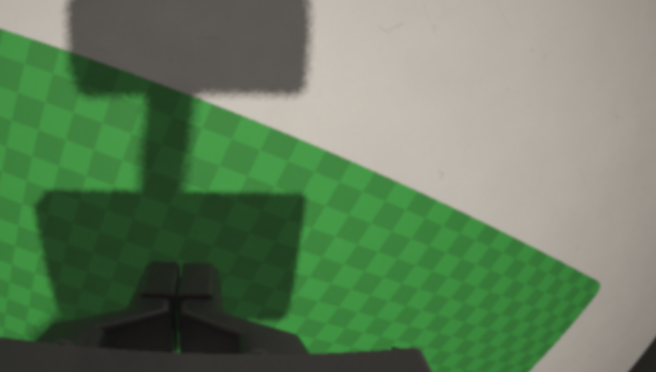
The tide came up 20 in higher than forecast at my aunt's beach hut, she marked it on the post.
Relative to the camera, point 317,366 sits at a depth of 2.5 in.
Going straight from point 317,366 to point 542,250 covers 7.5 in.
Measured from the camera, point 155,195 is 6 in away.
